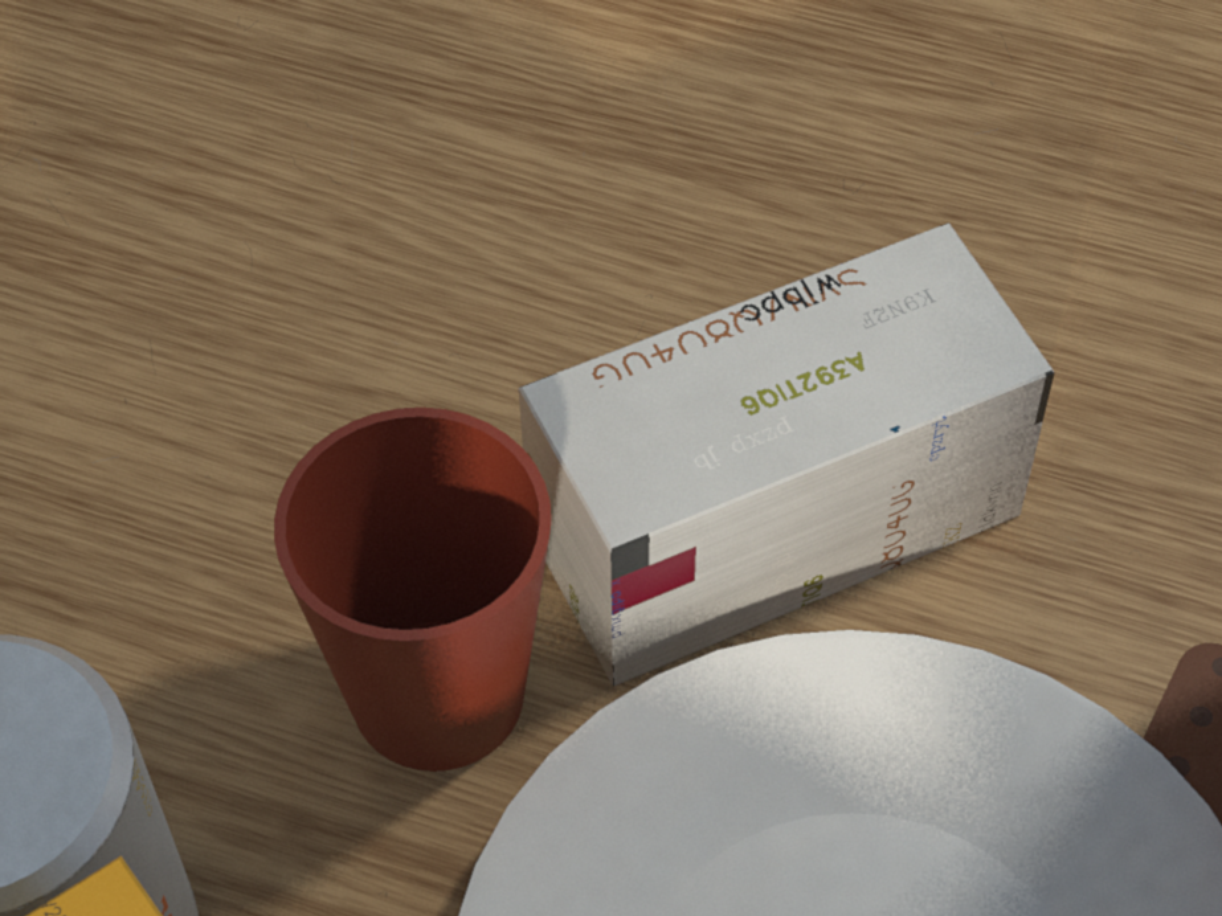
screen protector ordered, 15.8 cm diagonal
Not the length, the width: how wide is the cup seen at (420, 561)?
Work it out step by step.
Depth ≈ 61.9 cm
Endpoints: (315, 639), (550, 526)
Span in pixels = sqrt((550 - 315)^2 + (639 - 526)^2) = 261 px
Focal length ≈ 2430 px
Real span = depth * span in pixels / focal length = 61.9 * 261 / 2430 = 6.6 cm
